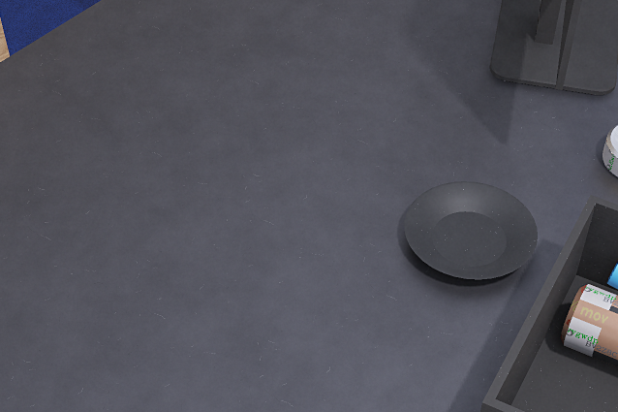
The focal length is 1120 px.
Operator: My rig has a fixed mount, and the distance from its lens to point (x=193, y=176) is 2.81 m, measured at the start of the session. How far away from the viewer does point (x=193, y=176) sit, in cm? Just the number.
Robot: 281
